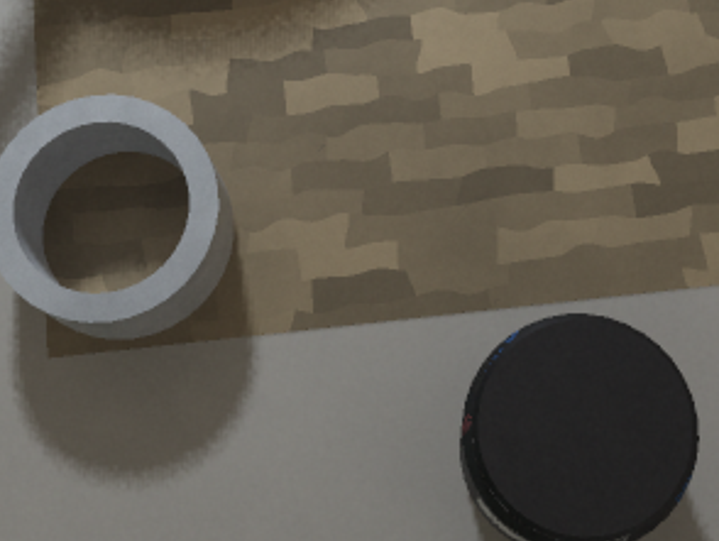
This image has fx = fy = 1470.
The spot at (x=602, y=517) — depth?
0.533 m
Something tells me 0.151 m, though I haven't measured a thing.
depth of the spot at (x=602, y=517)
0.533 m
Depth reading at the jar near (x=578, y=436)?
0.539 m
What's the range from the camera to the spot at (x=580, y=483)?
0.535 m
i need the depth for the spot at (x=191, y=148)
0.644 m
